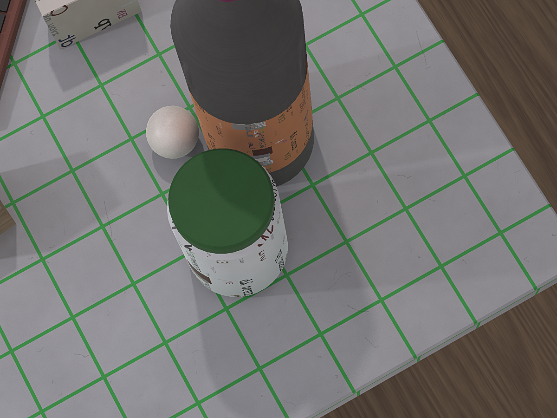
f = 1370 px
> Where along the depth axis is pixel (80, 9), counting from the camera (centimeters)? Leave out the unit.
110.7
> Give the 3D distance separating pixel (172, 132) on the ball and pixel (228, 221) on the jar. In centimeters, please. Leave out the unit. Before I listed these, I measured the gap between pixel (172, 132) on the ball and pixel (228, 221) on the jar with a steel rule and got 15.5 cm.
15.5
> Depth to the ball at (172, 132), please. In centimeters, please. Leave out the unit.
108.2
